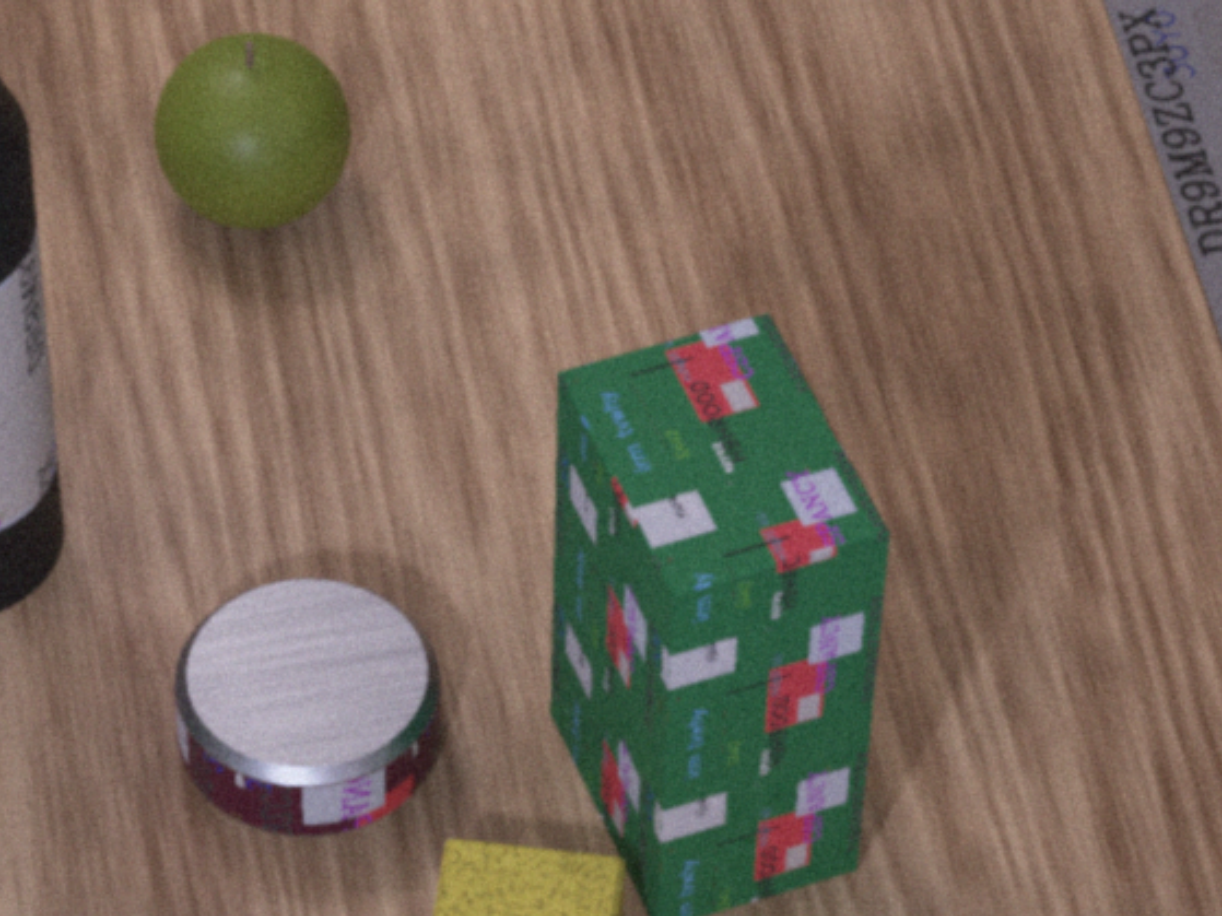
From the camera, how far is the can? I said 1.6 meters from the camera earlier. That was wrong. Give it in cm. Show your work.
True size ≈ 8.4 cm
Edges: (175, 707), (440, 707)
Size in the image = 440 − 175 = 265 px
Focal length ≈ 5460 px
Distance from the camera = focal length × true size ÷ size in the image = 5460 × 8.4 ÷ 265 = 173.1 cm
